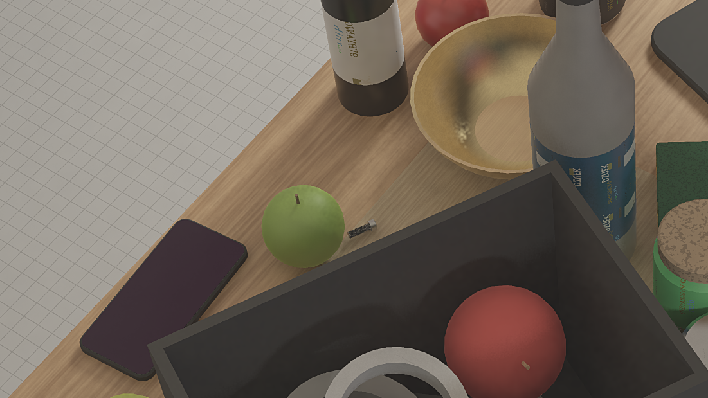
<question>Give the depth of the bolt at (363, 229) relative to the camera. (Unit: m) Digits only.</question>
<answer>1.69</answer>
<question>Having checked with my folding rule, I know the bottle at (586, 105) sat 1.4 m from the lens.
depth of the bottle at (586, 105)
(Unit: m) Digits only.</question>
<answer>1.4</answer>
